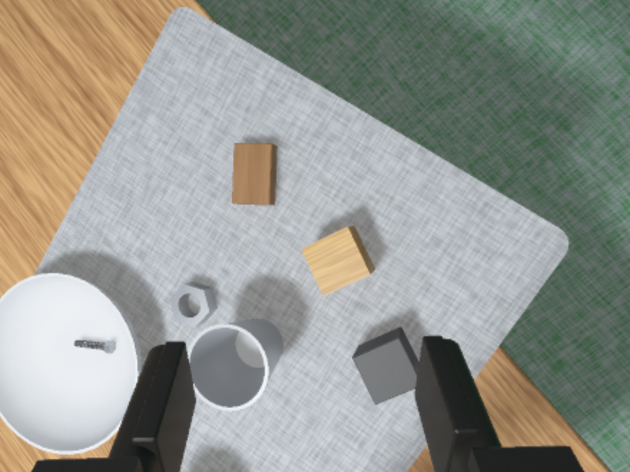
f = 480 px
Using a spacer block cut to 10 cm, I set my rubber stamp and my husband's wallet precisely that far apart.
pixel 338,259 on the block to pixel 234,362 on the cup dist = 15.5 cm
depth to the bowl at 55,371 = 53.1 cm
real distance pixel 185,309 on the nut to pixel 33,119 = 27.7 cm
